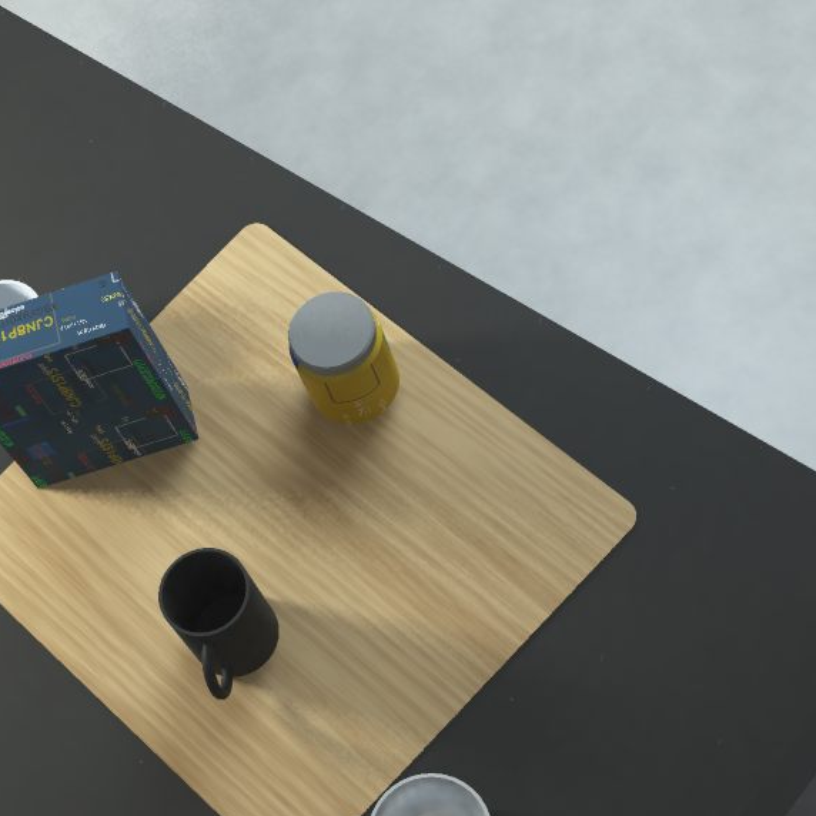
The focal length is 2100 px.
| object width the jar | 8 centimetres |
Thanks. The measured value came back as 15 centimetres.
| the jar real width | 15 centimetres |
